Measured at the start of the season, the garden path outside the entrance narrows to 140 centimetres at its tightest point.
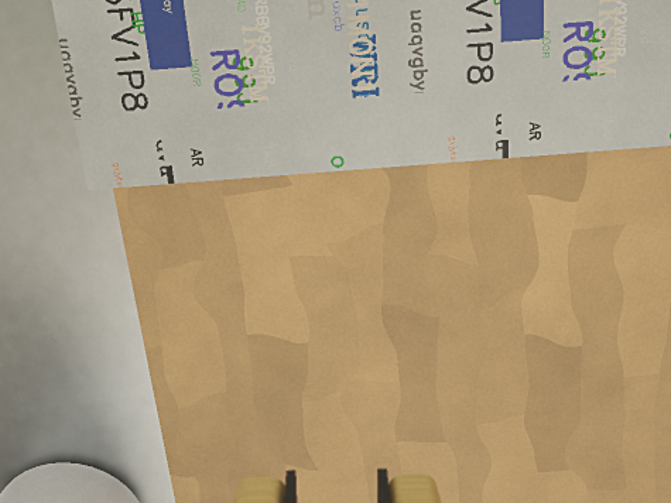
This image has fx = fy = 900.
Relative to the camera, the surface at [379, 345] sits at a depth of 34.3 centimetres.
